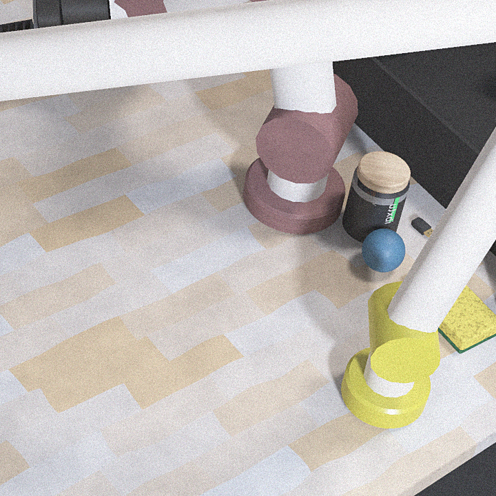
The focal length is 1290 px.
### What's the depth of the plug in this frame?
1.74 metres

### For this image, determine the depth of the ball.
1.64 metres

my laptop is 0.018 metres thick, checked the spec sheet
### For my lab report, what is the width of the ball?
0.06 metres

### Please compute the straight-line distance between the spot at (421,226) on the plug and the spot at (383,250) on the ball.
0.12 metres

